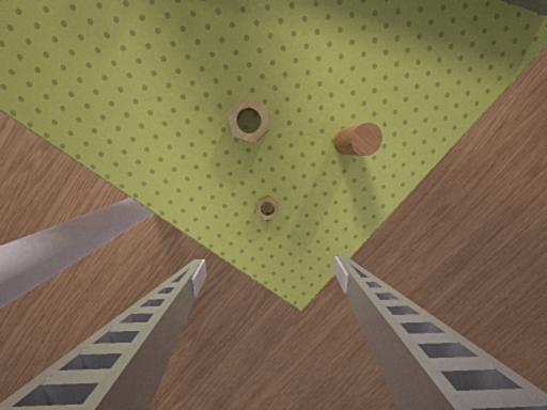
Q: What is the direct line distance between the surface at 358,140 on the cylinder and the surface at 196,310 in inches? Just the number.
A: 48.6
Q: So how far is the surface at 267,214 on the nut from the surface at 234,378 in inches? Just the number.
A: 57.8
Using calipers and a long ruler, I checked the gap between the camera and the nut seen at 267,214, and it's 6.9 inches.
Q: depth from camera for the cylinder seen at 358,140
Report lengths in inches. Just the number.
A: 5.5
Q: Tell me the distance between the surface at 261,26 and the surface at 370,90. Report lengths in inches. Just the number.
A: 3.4
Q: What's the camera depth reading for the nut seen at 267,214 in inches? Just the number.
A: 6.9
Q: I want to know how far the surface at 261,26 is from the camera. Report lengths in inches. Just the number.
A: 5.8
